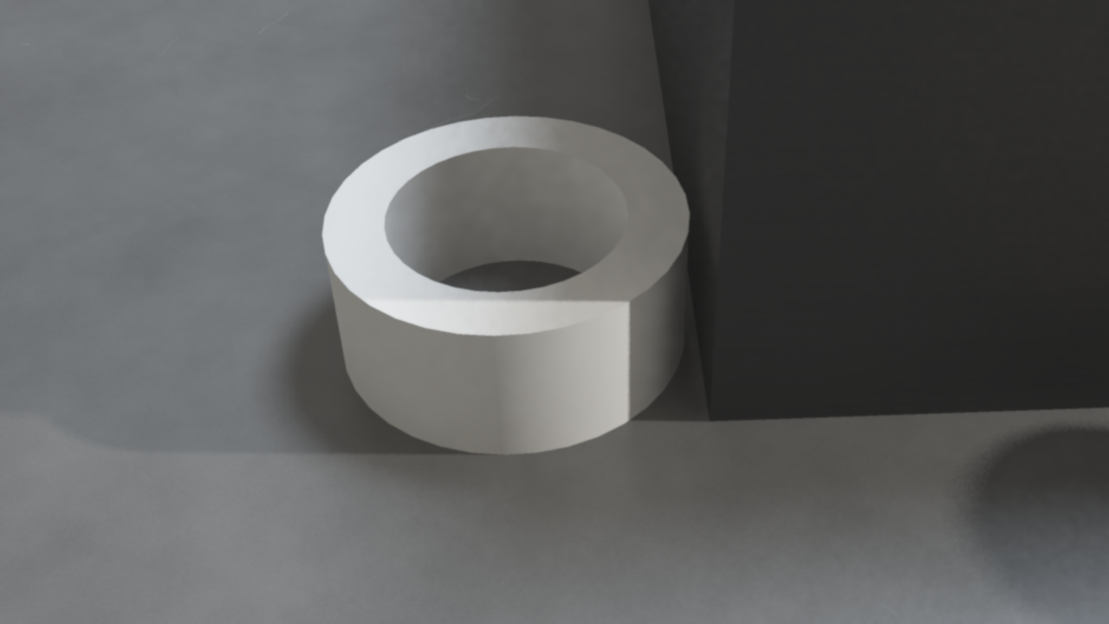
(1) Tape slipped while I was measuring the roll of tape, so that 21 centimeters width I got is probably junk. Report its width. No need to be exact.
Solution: around 11 centimeters
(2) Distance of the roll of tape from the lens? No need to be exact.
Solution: around 38 centimeters
